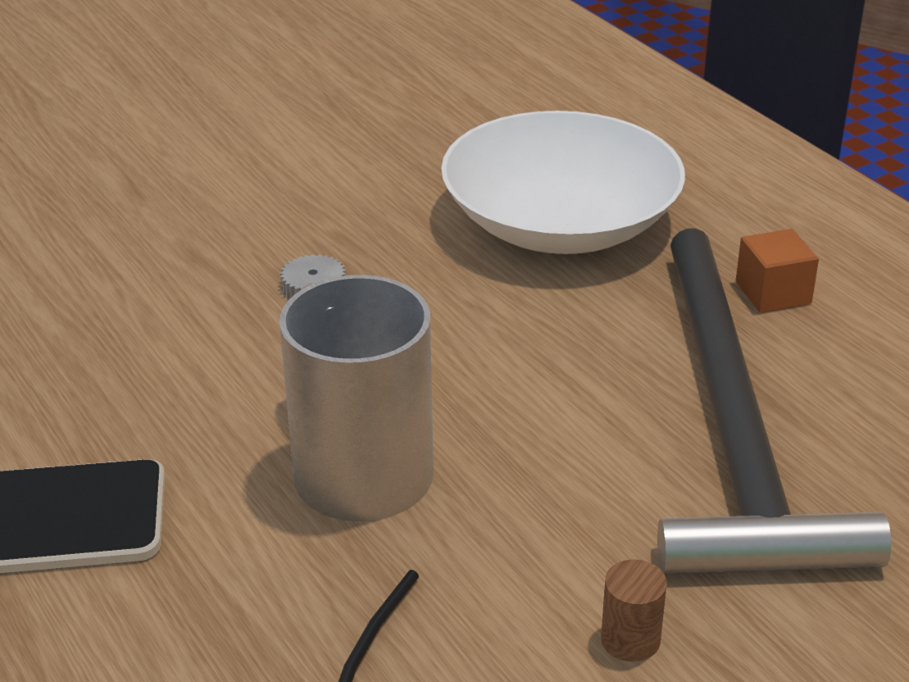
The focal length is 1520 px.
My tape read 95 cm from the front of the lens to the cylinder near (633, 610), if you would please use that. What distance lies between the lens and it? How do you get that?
Distance from the camera = 95.0 cm (your figure)
Answer: 95.0 cm
